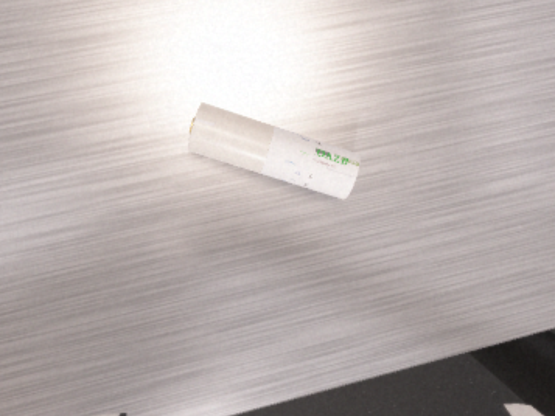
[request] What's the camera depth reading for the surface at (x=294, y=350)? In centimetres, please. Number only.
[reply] 23.1
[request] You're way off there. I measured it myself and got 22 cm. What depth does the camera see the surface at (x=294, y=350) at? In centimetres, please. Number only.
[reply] 22
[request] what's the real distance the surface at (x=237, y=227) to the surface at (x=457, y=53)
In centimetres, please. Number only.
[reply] 12.3
